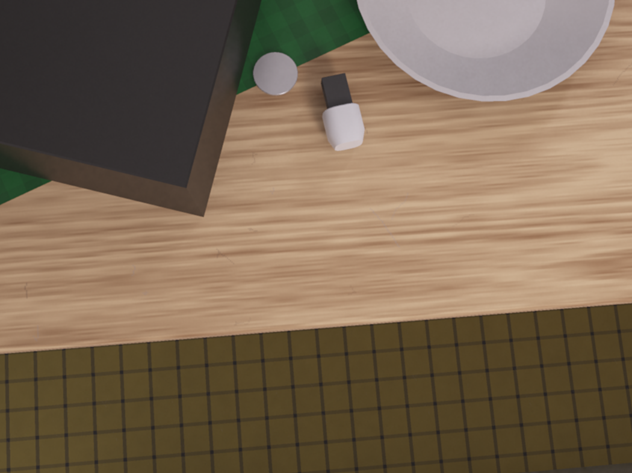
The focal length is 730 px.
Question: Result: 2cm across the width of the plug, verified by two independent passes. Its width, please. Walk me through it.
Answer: True size ≈ 2.0 cm (as stated)
No estimate is needed, so the answer is 2.0 cm.
